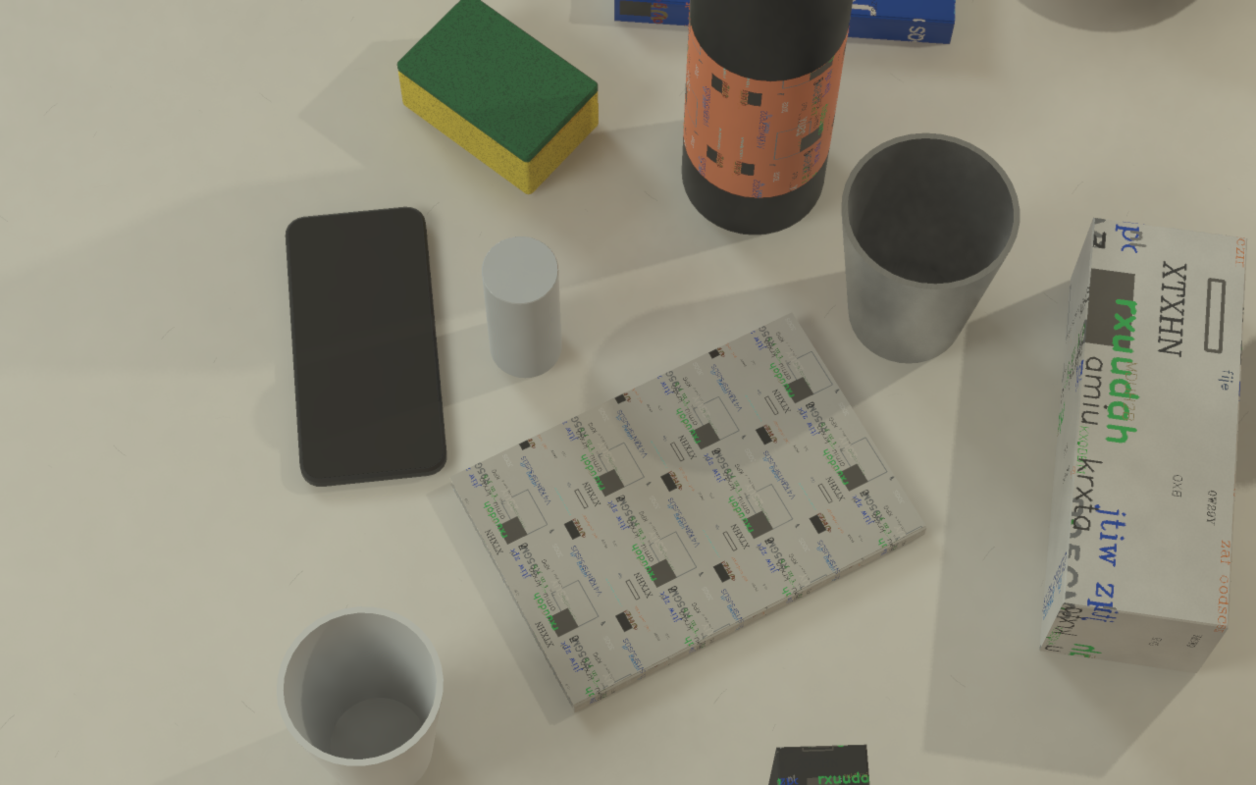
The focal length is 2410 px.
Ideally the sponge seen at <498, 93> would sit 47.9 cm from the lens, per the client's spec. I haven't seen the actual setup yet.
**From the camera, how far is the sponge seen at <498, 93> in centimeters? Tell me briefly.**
124.8 cm, roughly.

